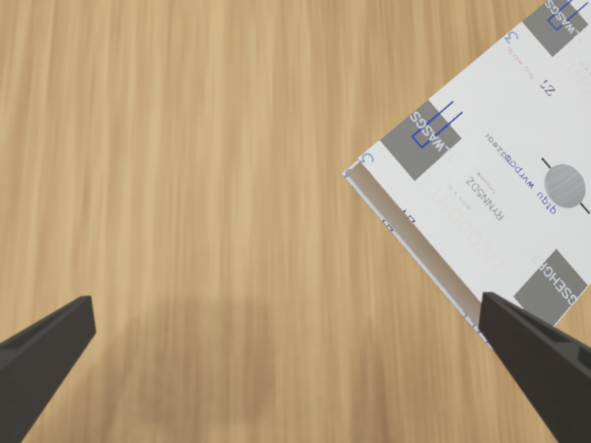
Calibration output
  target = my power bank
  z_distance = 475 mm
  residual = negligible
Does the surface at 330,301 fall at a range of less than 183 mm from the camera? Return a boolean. false
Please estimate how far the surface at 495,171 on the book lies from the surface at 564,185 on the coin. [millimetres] 38
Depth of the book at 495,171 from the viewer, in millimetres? 219
